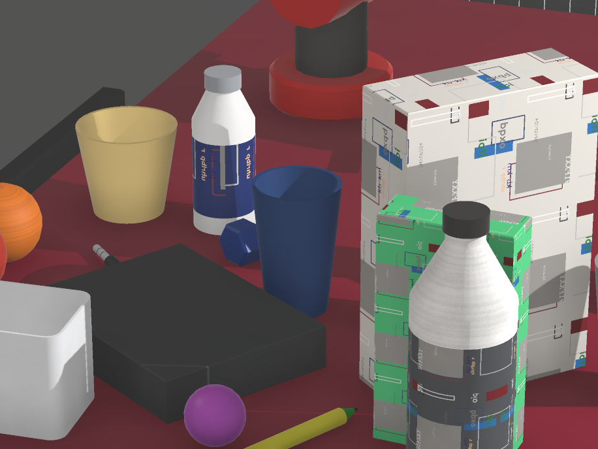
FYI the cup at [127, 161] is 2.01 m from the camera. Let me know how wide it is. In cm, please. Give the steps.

Distance ≈ 201.0 cm, as given
Endpoints: (83, 164), (170, 164)
Size in pixels = 170 - 83 = 87 px
Focal length ≈ 2450 px
True size = distance × size in pixels / focal length = 201.0 × 87 / 2450 = 7.1 cm
